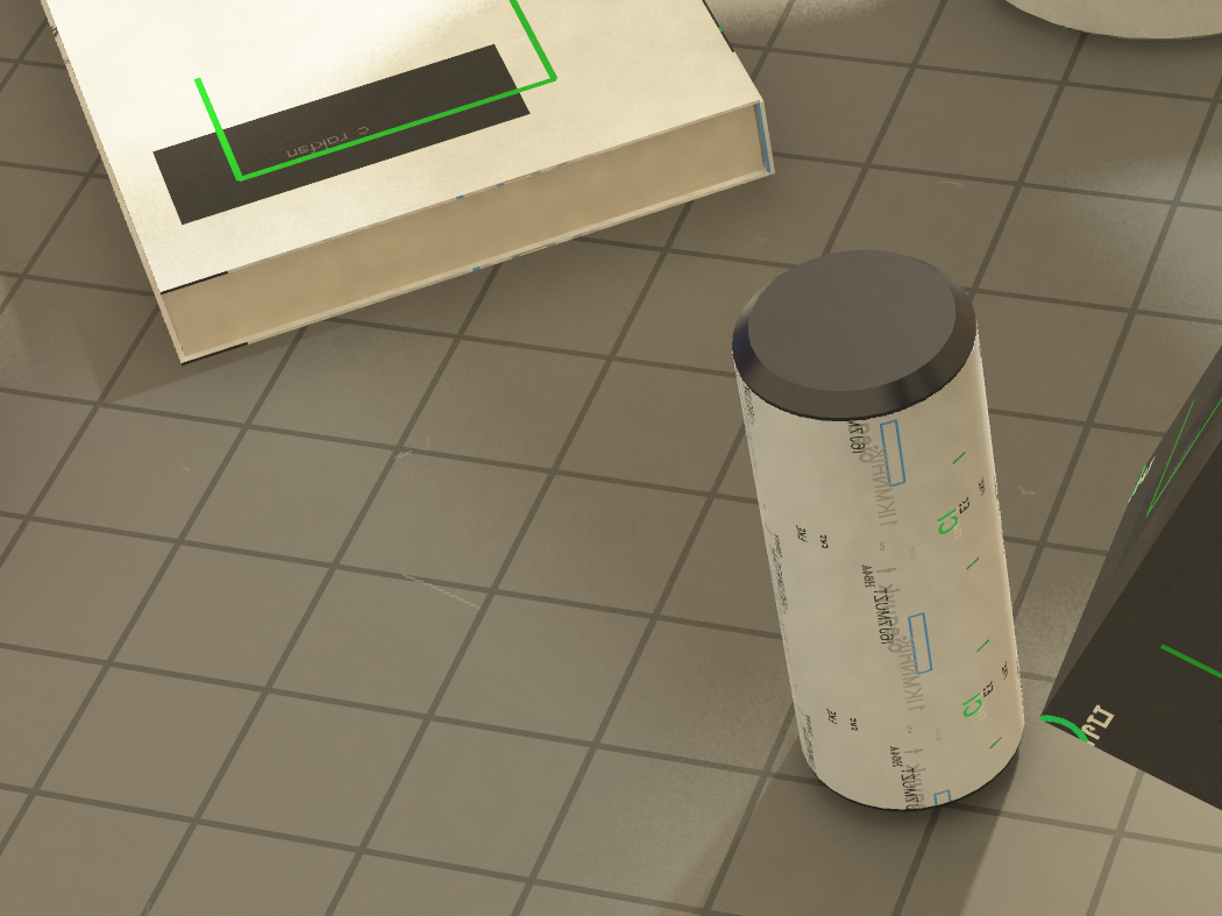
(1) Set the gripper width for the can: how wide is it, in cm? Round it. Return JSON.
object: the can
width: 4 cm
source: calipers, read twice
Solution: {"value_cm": 4}
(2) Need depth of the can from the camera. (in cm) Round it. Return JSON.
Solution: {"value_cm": 72}
